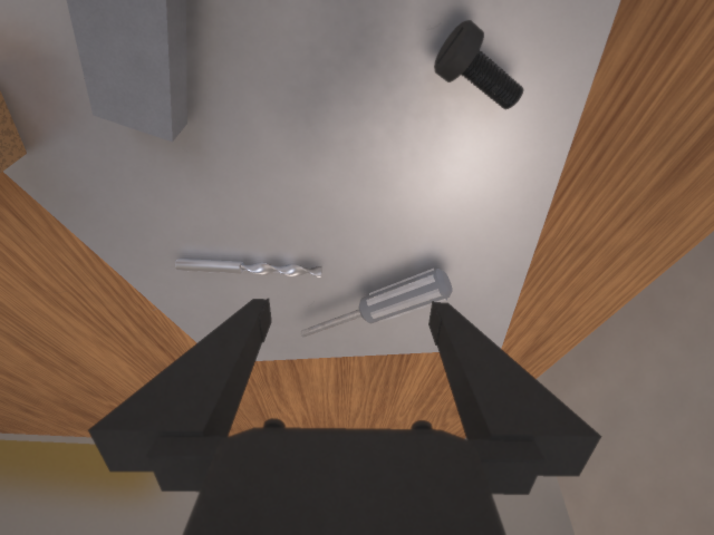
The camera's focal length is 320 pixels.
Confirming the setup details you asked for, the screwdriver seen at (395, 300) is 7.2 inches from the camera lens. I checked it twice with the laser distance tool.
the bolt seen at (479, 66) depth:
3.8 inches
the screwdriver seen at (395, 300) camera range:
7.2 inches
